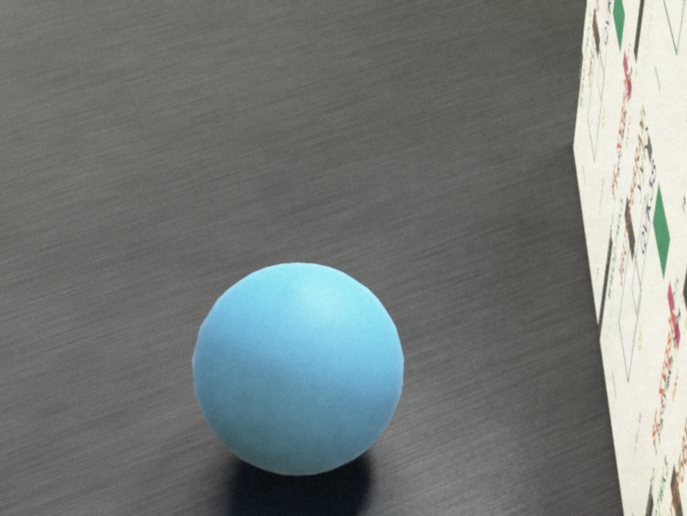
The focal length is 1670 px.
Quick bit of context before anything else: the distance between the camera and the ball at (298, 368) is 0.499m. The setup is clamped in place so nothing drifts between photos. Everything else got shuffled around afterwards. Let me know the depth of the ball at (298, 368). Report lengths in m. In camera coordinates, the ball at (298, 368) has a depth of 0.499m.
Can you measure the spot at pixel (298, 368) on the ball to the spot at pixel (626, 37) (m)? The vector from the spot at pixel (298, 368) on the ball to the spot at pixel (626, 37) has a length of 0.156m.
